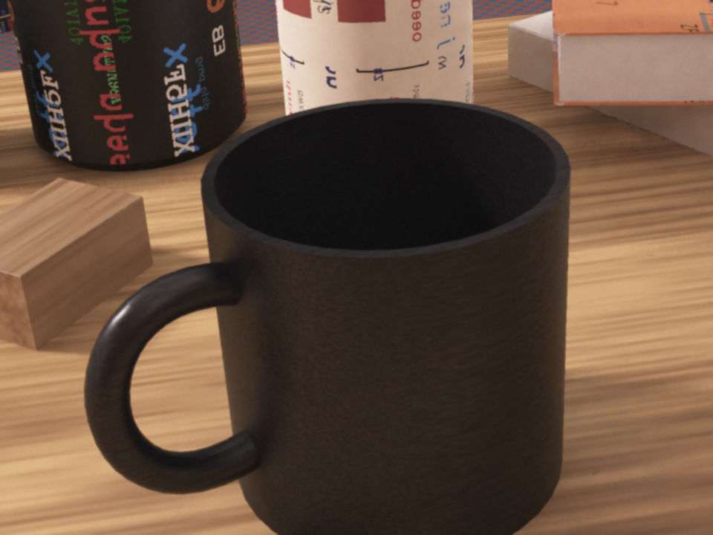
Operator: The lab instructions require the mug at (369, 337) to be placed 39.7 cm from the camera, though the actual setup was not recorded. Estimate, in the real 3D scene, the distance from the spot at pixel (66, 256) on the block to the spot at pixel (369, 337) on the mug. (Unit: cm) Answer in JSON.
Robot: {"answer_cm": 15.6}
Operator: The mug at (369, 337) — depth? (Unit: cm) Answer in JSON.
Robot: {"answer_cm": 26.5}
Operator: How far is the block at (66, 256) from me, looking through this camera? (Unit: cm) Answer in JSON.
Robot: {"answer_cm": 39}
